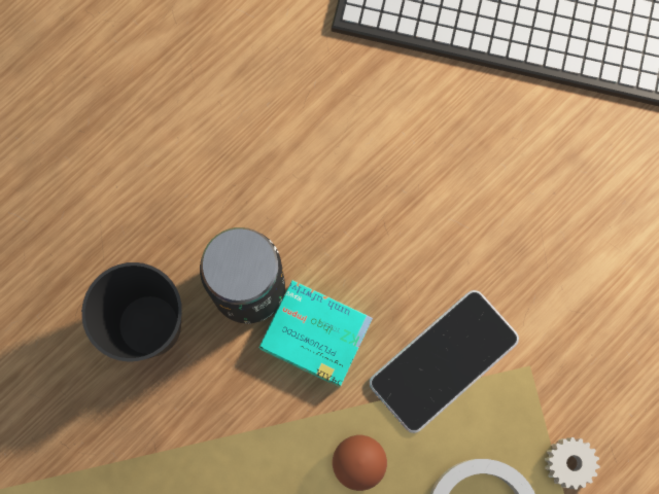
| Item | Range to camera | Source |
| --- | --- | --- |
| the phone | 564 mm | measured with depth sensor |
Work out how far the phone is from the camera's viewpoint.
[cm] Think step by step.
Distance ≈ 56.4 cm (given)
There's nothing to calculate: the depth is 56.4 cm.
